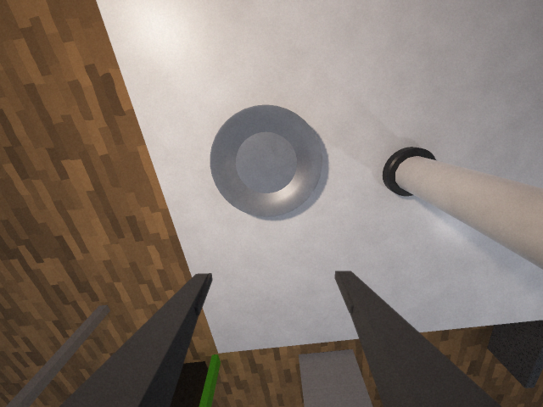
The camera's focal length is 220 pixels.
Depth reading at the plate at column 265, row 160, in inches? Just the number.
15.8
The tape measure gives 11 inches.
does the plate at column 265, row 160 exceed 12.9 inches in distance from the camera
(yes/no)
no
